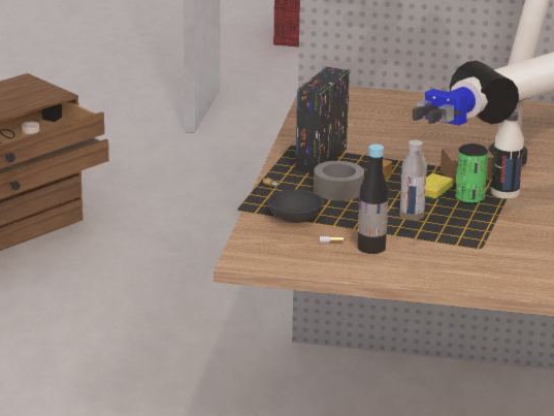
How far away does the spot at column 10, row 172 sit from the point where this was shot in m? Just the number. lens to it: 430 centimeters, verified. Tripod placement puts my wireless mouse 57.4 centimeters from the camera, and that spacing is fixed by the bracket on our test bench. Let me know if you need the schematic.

4.3

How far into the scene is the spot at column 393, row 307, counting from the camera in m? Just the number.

4.03

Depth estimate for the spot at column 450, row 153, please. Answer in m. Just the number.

3.33

